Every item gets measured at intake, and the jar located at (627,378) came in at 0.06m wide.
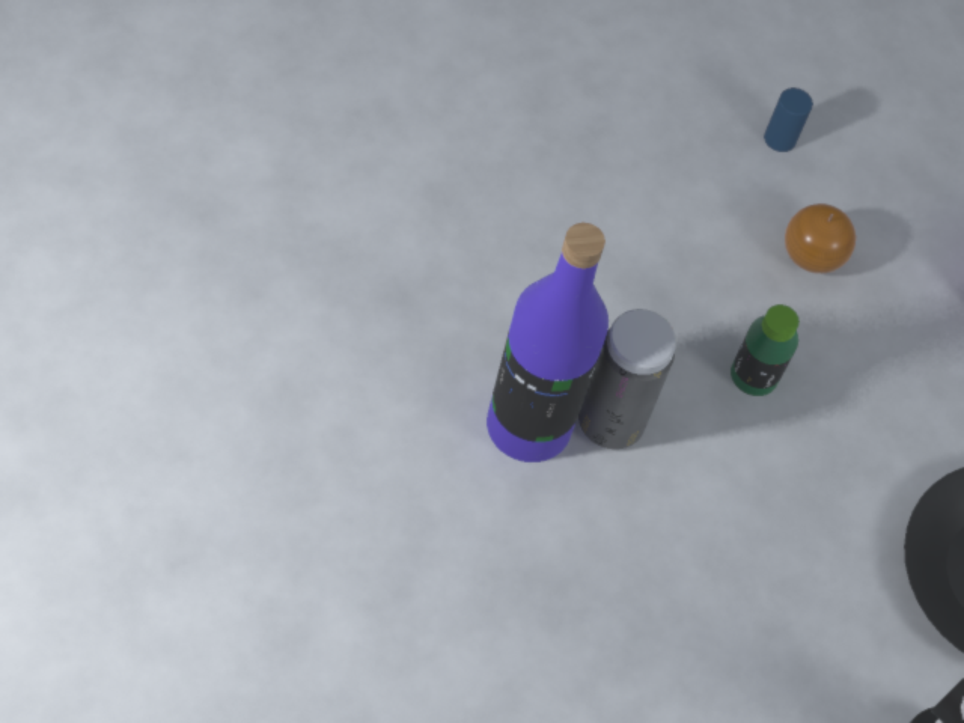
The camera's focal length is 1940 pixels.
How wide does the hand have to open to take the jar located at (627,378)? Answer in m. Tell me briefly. Width-wise, the jar located at (627,378) comes in at 0.06m.
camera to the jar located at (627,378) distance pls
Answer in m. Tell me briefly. The distance between the lens and the jar located at (627,378) is 1.7m.
